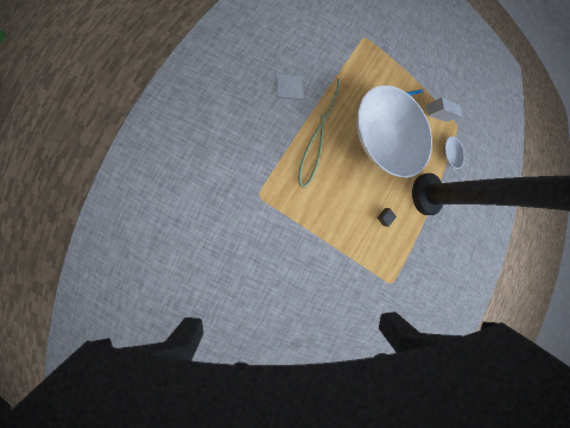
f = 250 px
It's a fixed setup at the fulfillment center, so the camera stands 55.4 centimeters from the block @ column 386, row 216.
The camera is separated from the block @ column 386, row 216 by 55.4 centimeters.
